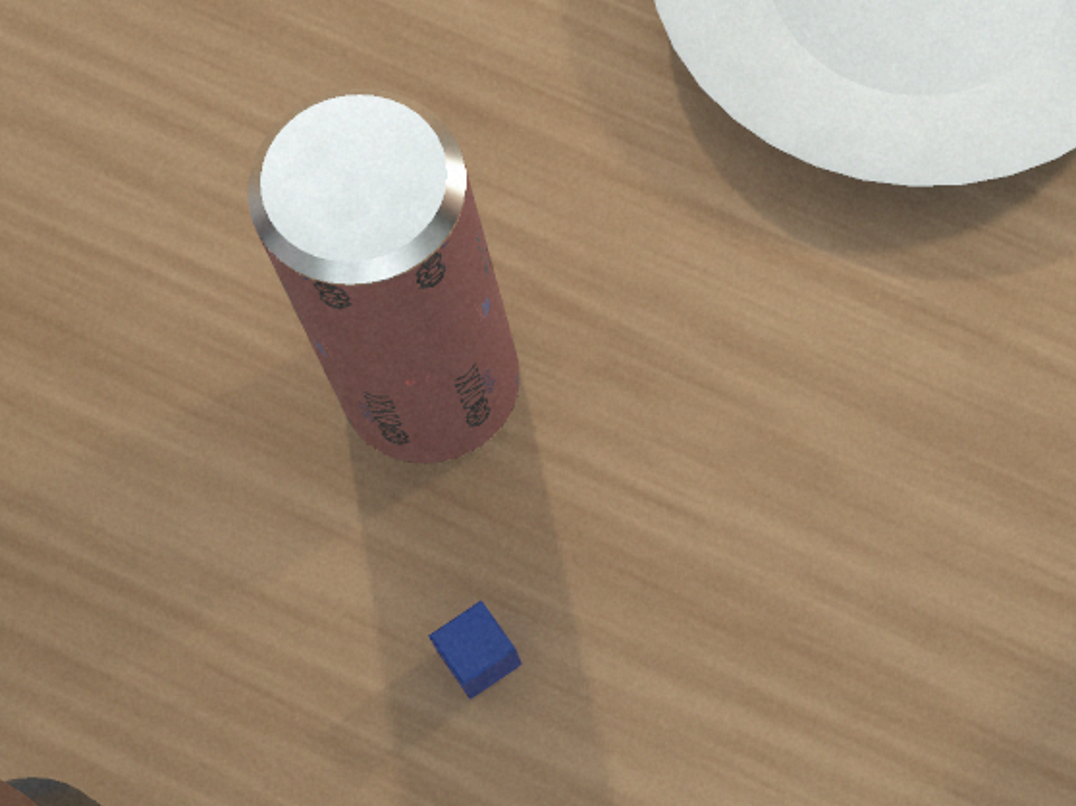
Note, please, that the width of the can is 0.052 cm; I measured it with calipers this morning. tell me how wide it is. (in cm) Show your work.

0.052 cm can't be right, so I'll go by the picture.
Distance ~ 57.9 cm
Edge pixels: (299, 320), (483, 231)
Apparent span = sqrt((483 - 299)**2 + (320 - 231)**2) = 204 px
Focal length ~ 2310 px
Real span = distance * apparent span / focal length = 57.9 * 204 / 2310 = 5.1 cm
